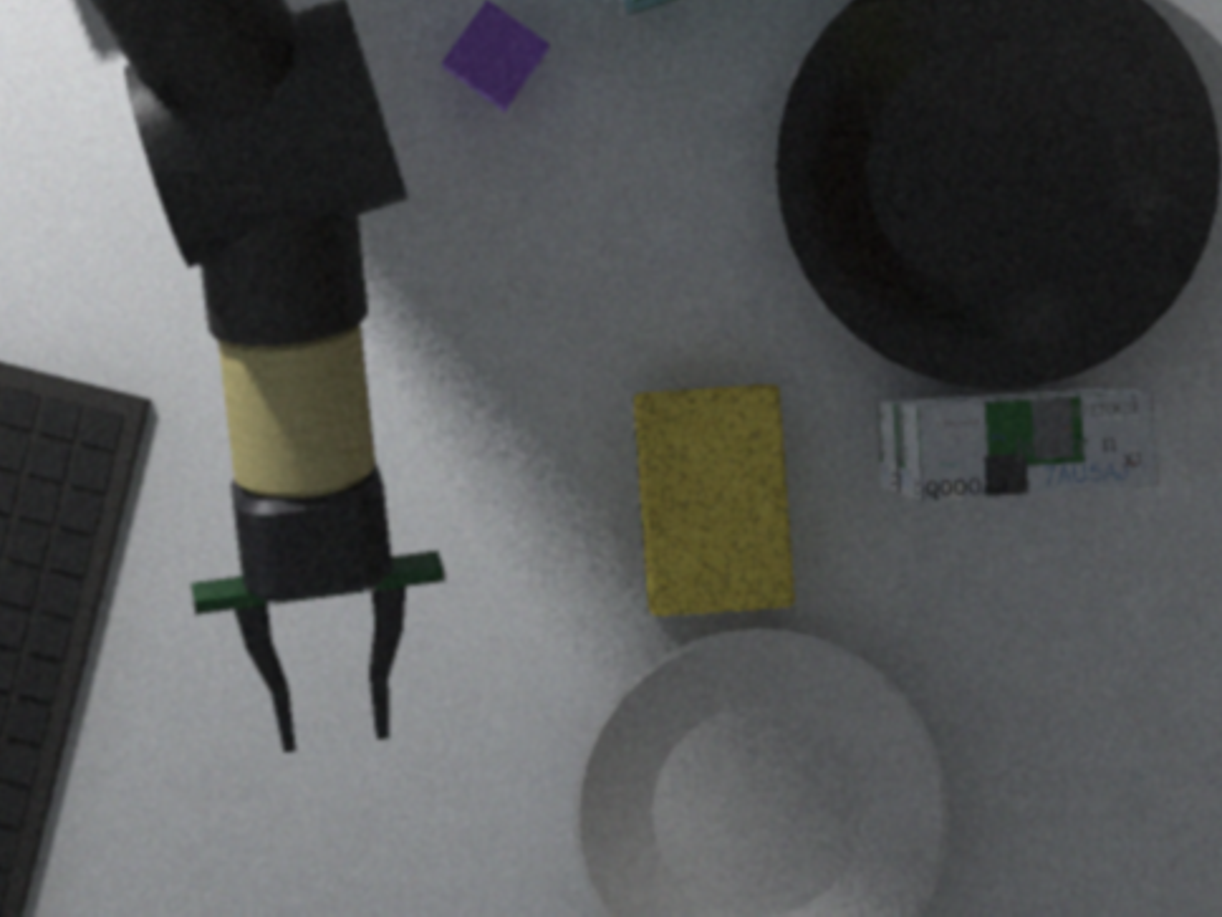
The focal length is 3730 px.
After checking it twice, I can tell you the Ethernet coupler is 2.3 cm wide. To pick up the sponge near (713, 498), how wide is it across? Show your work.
Depth ≈ 162.7 cm
Opposite edges: (642, 504), (786, 494)
Apparent size = sqrt((786 - 642)^2 + (504 - 494)^2) = 144 px
Physical size = depth * apparent size / focal length = 162.7 * 144 / 3730 = 6.3 cm
